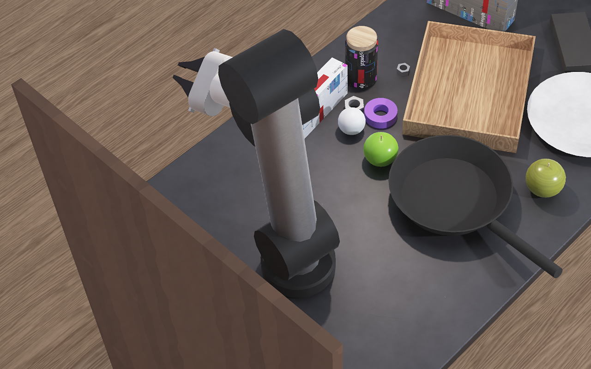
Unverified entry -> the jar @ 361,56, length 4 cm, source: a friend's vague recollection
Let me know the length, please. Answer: 13 cm
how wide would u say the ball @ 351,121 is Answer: 5 cm
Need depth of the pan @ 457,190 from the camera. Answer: 212 cm
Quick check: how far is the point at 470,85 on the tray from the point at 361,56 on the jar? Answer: 25 cm
